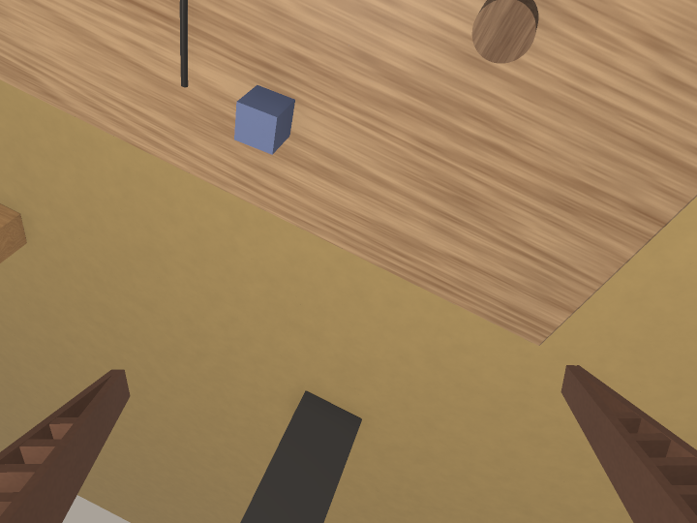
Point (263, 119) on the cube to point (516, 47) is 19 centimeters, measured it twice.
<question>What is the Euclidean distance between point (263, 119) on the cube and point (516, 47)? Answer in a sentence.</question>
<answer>Between point (263, 119) on the cube and point (516, 47), the distance is 19 centimeters.</answer>
